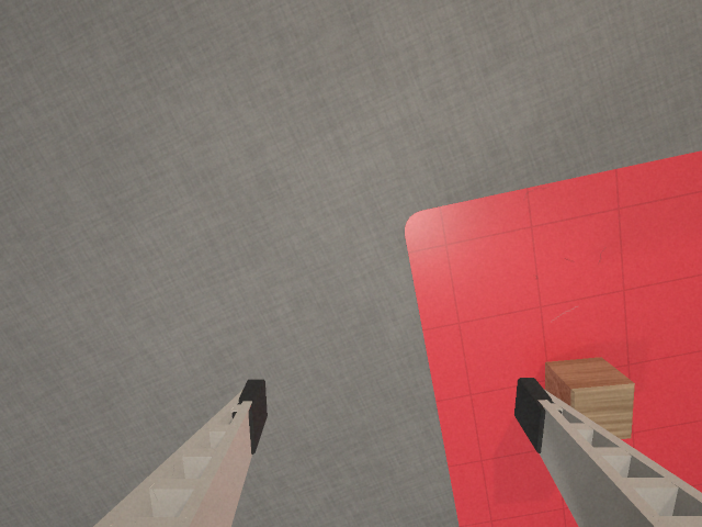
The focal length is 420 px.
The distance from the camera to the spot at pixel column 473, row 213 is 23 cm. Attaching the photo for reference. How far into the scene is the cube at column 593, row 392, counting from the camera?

Along the camera's viewing axis, the cube at column 593, row 392 is 21.9 cm out.

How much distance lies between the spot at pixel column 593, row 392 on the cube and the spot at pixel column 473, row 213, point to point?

The spot at pixel column 593, row 392 on the cube and the spot at pixel column 473, row 213 are 11.2 cm apart.

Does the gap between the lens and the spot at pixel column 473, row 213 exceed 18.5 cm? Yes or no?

yes

